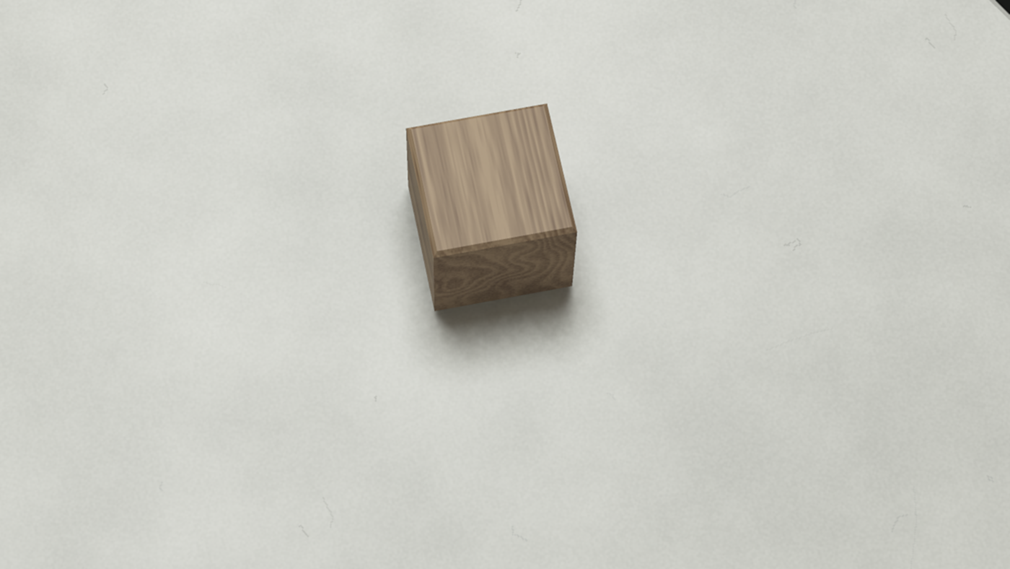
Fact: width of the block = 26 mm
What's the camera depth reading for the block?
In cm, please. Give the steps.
True size ≈ 2.6 cm, as given
Edge pixels: (415, 220), (567, 192)
Apparent size = √((567 − 415)² + (220 − 192)²) = 155 px
Focal length ≈ 2880 px
Depth = focal length × true size ÷ apparent size = 2880 × 2.6 ÷ 155 = 48.3 cm
